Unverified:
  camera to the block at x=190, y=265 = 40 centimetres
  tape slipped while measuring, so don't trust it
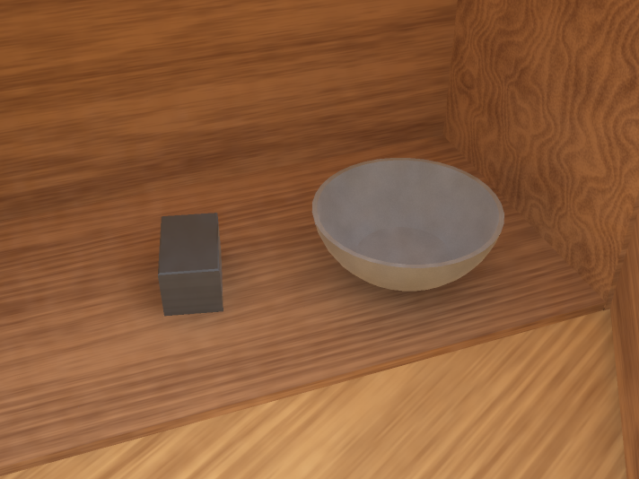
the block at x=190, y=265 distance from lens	45.2 centimetres
